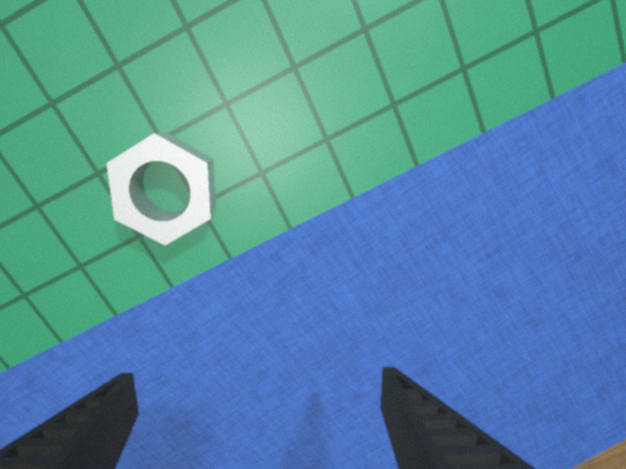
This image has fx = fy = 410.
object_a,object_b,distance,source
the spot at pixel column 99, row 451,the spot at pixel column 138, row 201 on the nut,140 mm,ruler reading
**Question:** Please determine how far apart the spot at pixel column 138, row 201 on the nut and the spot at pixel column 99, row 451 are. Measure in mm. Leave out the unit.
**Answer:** 140

